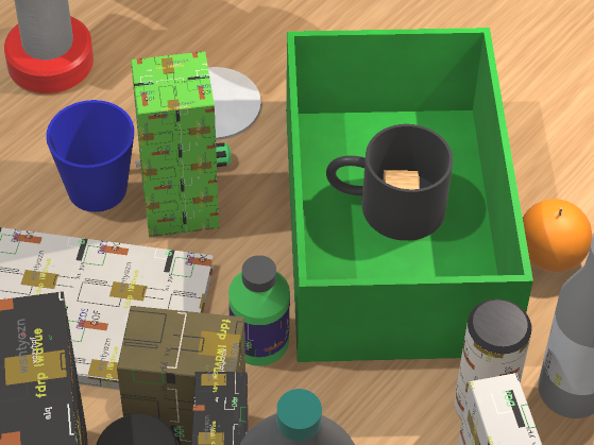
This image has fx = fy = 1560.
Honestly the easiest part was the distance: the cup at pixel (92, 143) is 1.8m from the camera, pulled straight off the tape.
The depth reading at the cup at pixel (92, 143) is 1.8m.
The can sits 1.48m from the camera.
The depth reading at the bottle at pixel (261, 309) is 1.58m.
